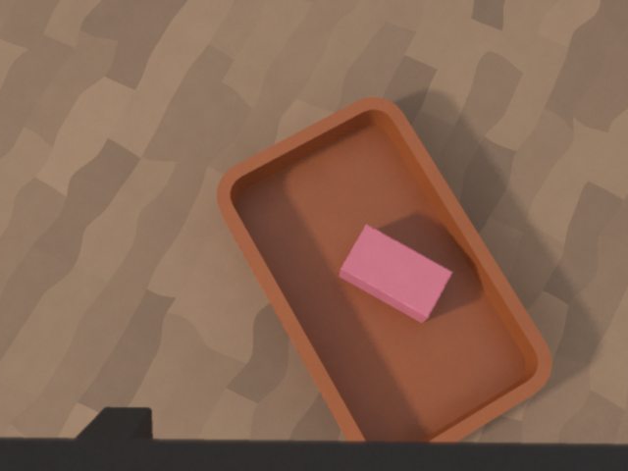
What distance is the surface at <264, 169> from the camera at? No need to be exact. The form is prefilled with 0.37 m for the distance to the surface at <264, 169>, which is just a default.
0.35 m

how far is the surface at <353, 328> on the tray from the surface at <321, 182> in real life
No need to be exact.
0.07 m

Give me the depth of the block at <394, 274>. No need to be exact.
0.34 m

